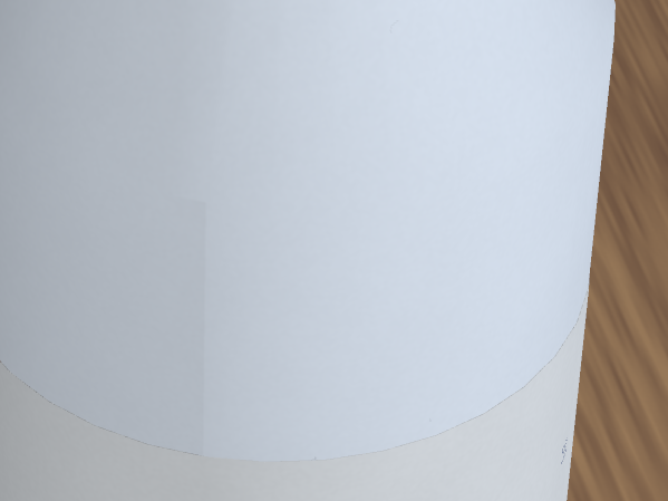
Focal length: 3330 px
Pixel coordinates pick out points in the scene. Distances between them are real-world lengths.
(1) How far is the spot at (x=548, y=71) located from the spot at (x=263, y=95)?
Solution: 3.3 centimetres
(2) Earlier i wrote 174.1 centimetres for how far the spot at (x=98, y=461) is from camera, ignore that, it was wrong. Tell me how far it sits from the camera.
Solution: 37.4 centimetres
